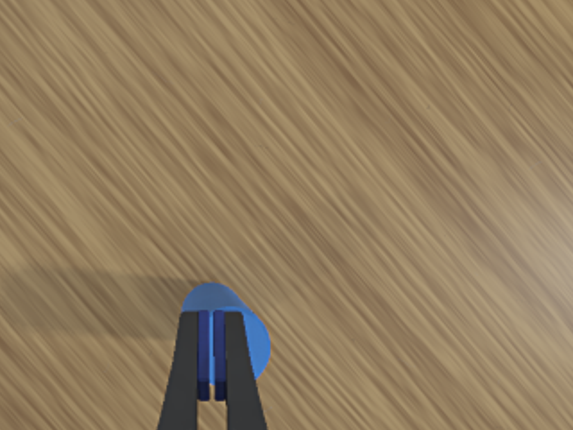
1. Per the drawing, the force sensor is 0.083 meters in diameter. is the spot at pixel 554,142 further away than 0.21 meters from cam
yes
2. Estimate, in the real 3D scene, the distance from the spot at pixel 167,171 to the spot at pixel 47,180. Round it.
about 0.06 meters
